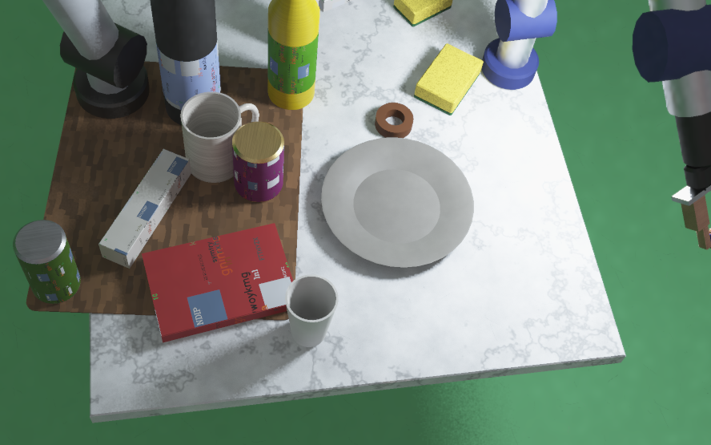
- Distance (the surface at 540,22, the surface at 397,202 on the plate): 0.36 metres
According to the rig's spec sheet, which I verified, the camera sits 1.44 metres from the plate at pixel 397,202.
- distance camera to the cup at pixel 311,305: 1.31 metres
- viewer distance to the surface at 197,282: 1.32 metres
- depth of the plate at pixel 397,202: 1.44 metres
